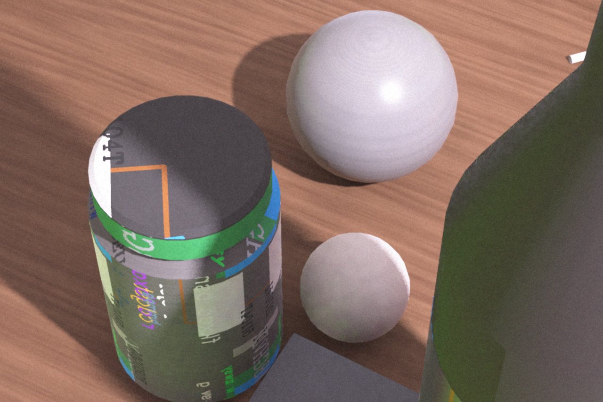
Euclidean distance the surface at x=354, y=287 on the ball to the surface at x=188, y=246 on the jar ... 0.086 m.
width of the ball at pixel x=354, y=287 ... 0.039 m.
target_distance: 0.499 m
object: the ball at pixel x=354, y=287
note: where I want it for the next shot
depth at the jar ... 0.418 m.
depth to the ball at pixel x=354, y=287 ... 0.485 m.
